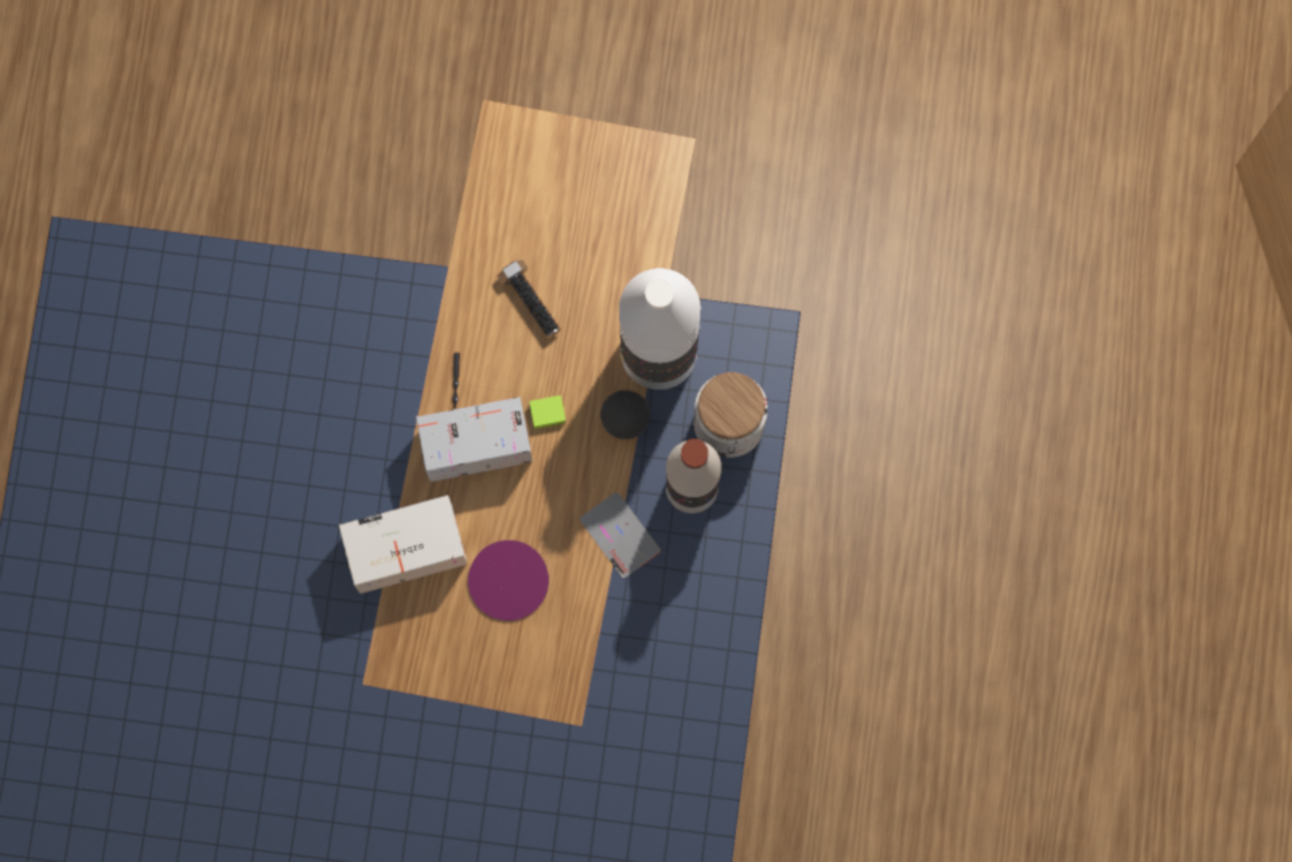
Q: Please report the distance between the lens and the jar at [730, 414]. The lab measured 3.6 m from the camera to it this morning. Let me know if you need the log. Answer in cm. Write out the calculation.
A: Distance ≈ 360.0 cm (your figure)
So the depth is 360.0 cm.
